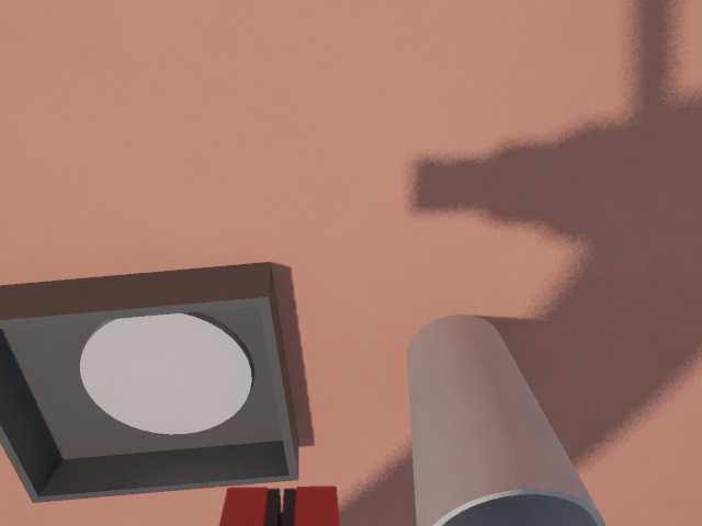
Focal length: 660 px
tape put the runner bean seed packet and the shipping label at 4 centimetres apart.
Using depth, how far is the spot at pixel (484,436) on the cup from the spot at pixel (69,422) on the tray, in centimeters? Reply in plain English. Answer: About 22.9 centimetres, straight-line.
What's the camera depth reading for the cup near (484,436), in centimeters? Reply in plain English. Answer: The depth is 26.1 centimetres.
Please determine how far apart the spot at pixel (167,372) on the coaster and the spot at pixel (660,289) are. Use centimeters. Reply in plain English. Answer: Just about 25.4 centimetres.
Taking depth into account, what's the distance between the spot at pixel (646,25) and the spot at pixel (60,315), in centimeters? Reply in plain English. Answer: Just about 27 centimetres.
